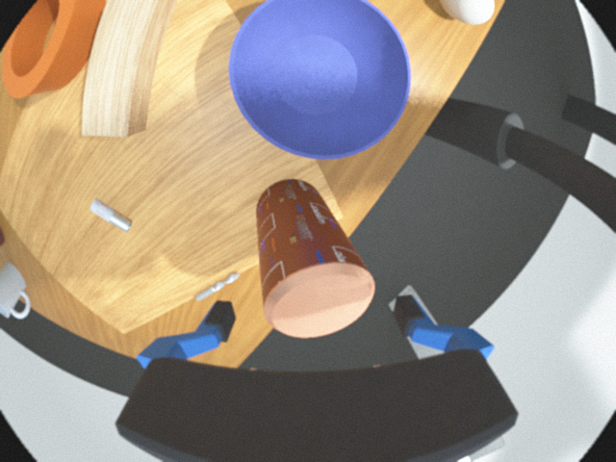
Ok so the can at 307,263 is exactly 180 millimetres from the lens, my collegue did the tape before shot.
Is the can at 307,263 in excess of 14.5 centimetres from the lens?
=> yes
